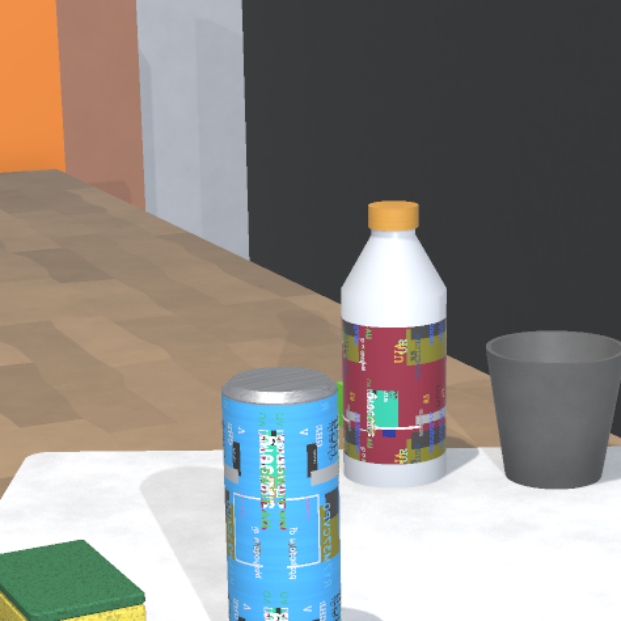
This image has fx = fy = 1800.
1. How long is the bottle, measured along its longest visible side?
17.2 centimeters
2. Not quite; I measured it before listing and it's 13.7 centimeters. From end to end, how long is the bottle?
13.7 centimeters
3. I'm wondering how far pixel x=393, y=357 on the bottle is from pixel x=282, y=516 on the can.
22 centimeters
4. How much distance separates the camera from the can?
64.2 centimeters
